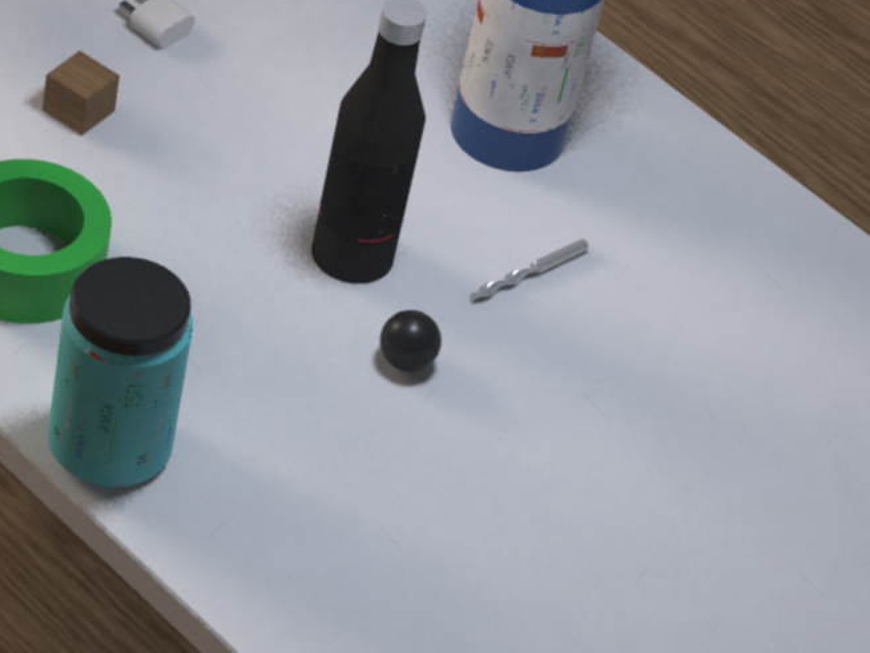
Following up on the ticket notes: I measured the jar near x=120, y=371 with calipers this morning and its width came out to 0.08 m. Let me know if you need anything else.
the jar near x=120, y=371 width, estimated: 0.08 m
